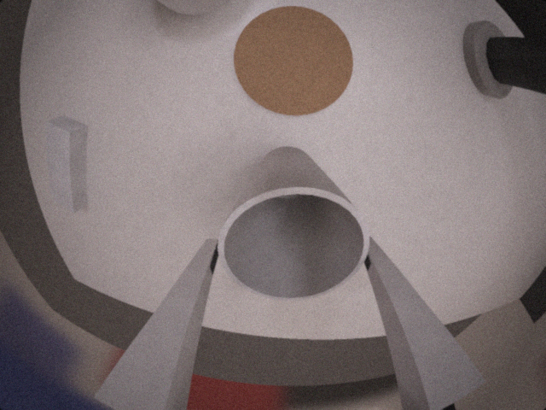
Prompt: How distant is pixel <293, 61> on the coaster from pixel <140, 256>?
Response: 298 mm.

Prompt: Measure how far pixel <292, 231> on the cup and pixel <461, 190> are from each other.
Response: 227 mm.

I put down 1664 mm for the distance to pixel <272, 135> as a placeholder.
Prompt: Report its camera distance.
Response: 172 mm.

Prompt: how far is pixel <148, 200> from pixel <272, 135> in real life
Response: 152 mm.

